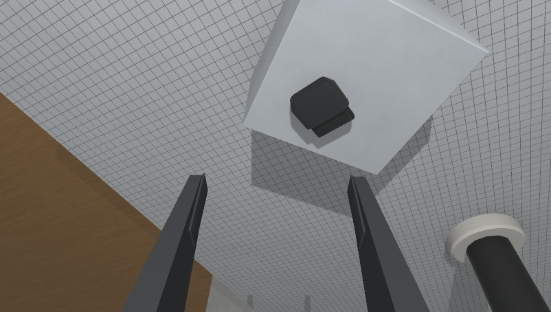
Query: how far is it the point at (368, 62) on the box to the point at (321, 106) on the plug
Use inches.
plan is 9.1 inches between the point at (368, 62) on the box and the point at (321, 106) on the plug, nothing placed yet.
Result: Approximately 1.6 inches
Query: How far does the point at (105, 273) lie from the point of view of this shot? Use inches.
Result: Approximately 91.4 inches
